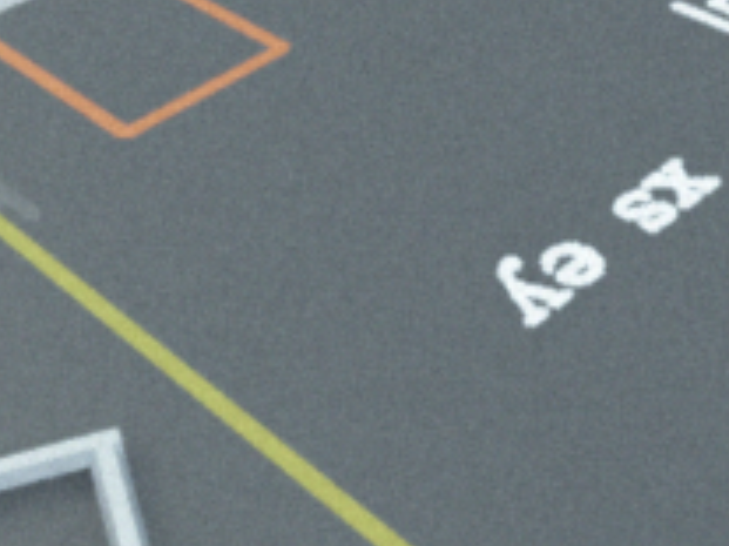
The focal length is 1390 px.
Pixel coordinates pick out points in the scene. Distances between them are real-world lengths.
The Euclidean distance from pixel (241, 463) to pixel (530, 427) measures 3.8 centimeters.
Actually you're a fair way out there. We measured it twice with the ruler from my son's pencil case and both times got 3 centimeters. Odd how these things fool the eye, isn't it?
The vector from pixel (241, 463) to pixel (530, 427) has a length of 3 centimeters.
